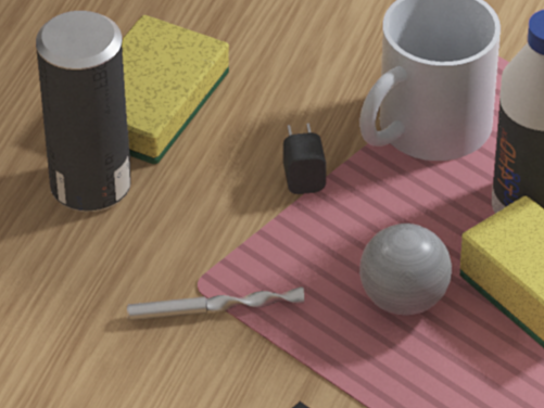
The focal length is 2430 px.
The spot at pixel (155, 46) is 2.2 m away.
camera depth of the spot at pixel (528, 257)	2 m.
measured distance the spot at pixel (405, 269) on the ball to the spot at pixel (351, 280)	0.1 m.
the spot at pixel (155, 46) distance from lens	2.2 m.
